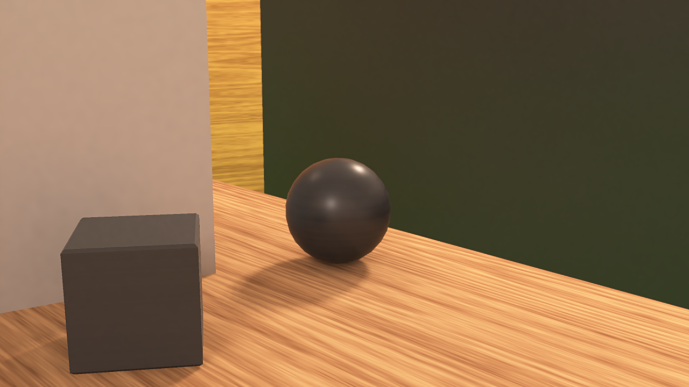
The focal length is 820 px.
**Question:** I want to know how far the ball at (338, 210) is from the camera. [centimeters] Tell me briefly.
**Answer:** 36.1 cm, roughly.

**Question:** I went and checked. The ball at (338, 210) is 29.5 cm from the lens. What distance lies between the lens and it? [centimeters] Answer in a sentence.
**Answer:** The answer is 29.5 cm.

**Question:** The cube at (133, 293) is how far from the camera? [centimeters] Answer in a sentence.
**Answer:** The depth is 21.8 cm.

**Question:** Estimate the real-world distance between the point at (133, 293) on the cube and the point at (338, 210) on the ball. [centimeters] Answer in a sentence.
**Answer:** It comes to 9.6 cm.

